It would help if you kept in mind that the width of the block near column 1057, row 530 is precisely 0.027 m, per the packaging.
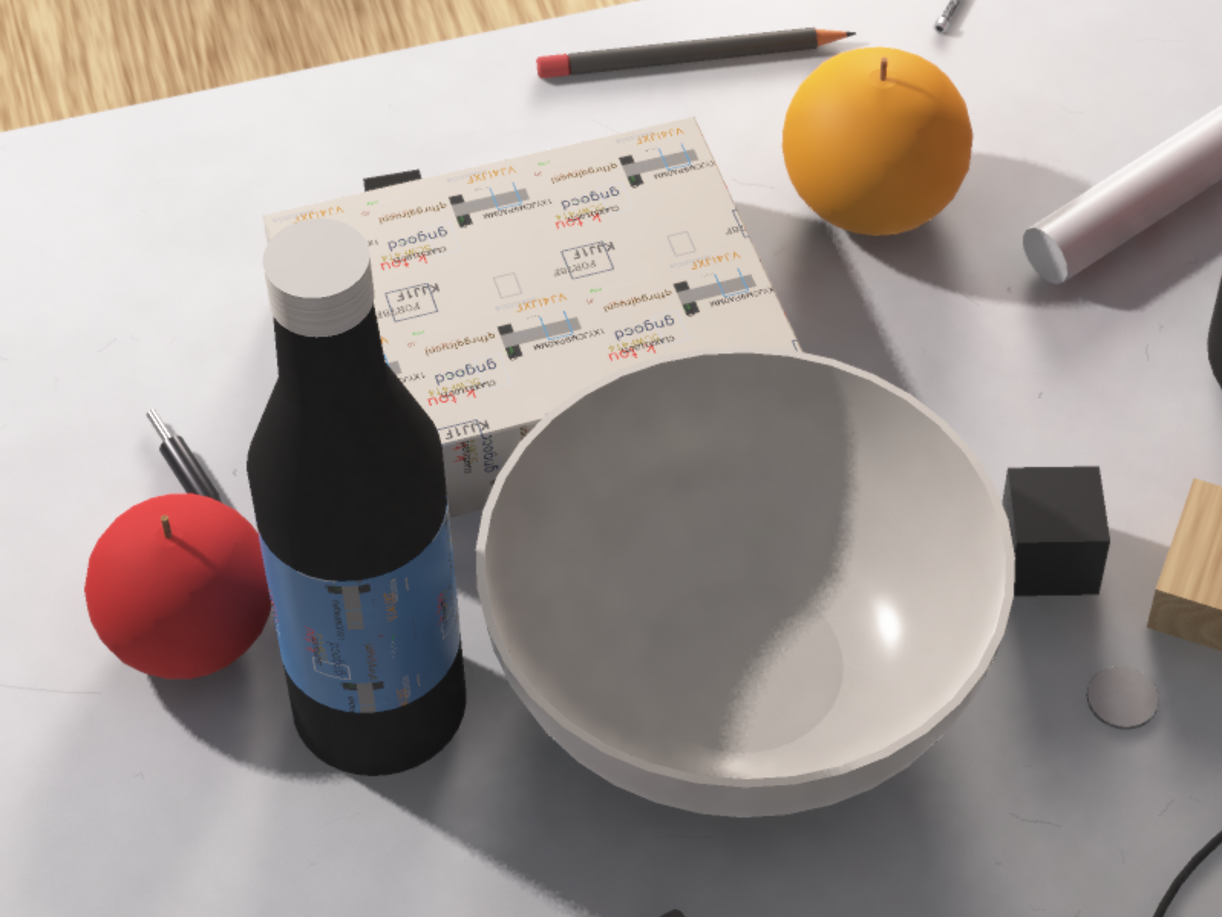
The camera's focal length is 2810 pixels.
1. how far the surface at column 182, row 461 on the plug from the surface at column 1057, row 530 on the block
0.253 m
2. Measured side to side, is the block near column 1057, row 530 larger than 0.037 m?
no
